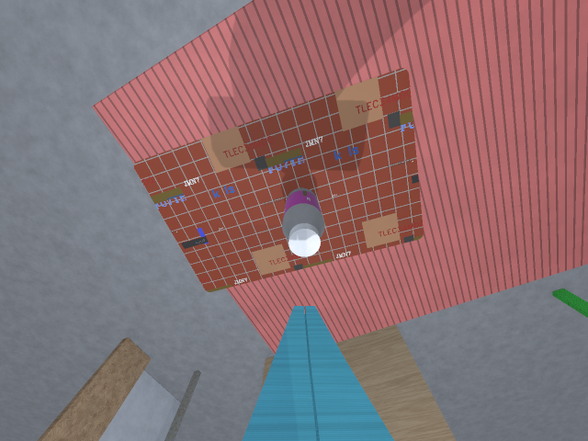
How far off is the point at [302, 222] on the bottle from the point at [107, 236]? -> 1359 millimetres
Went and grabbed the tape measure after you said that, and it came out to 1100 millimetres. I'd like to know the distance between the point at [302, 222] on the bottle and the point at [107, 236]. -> 1100 millimetres
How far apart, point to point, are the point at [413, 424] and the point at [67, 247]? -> 1520 millimetres
